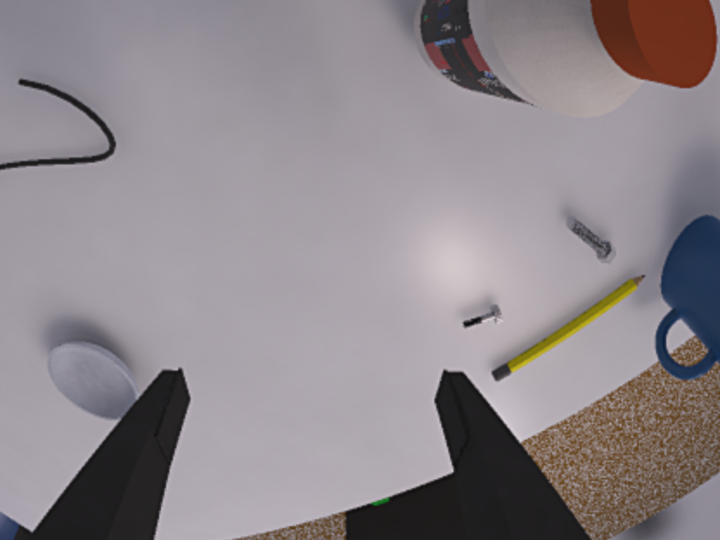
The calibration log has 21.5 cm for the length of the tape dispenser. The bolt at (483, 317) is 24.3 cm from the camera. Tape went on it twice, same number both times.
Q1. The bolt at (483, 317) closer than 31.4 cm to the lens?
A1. yes

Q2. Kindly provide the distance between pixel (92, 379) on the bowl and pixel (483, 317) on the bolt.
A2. 30.3 cm

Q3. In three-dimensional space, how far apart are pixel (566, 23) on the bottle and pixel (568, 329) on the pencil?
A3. 23 cm

